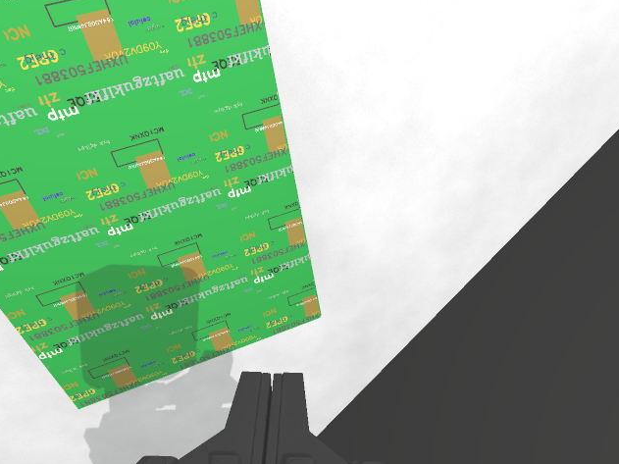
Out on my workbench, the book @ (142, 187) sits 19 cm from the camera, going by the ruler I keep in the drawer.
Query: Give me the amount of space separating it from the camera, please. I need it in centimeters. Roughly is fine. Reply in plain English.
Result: It's 19 cm away.
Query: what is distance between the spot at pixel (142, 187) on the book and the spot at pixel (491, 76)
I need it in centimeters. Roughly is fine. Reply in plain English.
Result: It comes to 18 cm.
